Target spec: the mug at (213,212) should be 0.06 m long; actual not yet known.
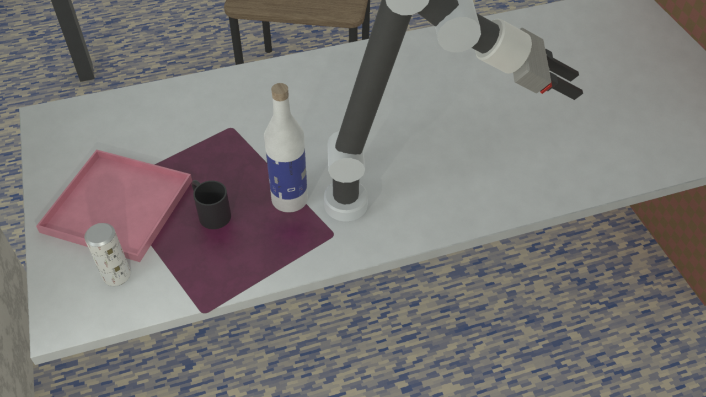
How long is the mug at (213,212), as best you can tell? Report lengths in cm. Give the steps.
Depth ≈ 146.1 cm
Edges: (207, 180), (216, 228)
Span in pixels = √((216 − 207)² + (228 − 180)²) = 49 px
Focal length ≈ 730 px
Actual span = depth × span in pixels ÷ focal length = 146.1 × 49 ÷ 730 = 9.8 cm
